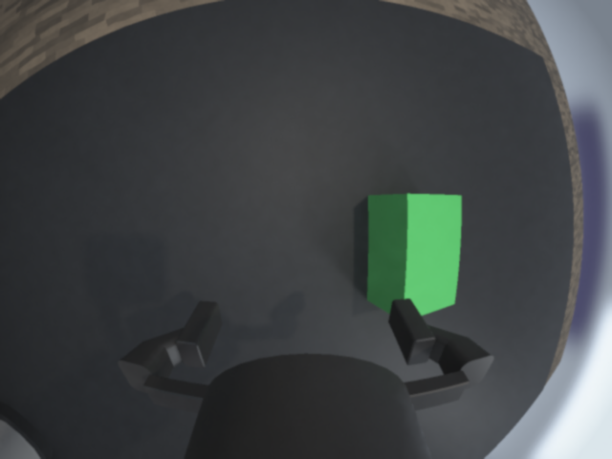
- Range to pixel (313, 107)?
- 163 mm.
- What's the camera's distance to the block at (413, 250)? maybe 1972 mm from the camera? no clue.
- 146 mm.
